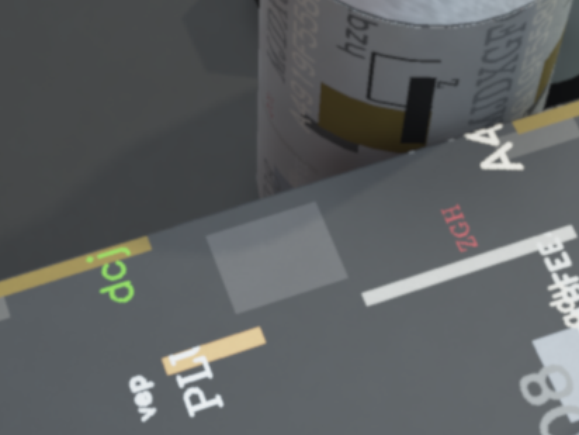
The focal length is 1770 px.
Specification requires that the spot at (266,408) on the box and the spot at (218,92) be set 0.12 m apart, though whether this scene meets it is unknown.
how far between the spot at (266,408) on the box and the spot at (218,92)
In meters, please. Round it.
Roughly 0.15 m.
